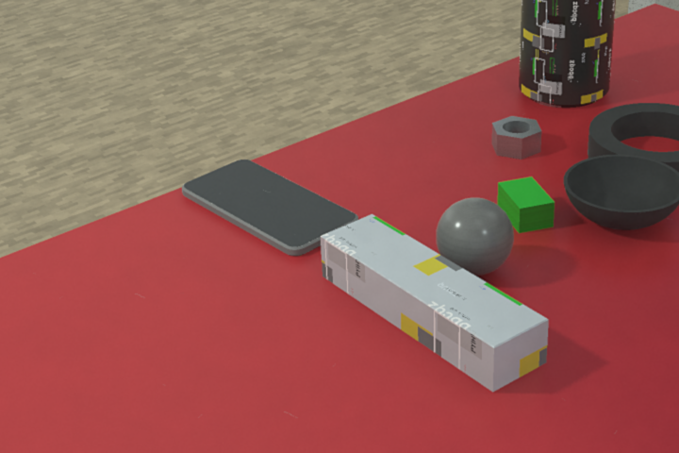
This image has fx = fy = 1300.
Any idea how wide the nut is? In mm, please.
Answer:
41 mm
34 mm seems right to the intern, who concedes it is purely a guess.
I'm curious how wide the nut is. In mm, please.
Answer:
41 mm
